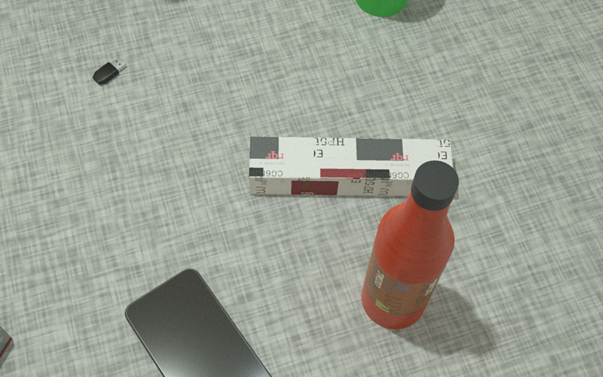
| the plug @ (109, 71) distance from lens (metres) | 0.851 |
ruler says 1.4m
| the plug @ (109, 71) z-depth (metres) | 1.4 |
